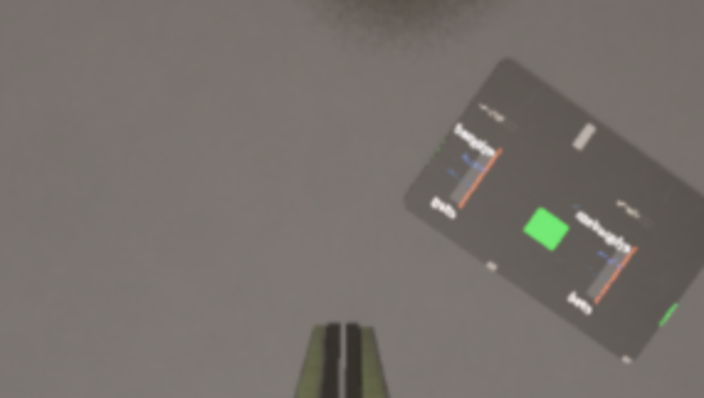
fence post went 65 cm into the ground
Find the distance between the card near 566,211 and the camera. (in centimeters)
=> 22.5
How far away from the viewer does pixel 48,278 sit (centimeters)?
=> 22.2
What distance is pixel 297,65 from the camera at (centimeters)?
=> 21.7
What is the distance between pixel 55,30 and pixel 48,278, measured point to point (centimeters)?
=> 7.4
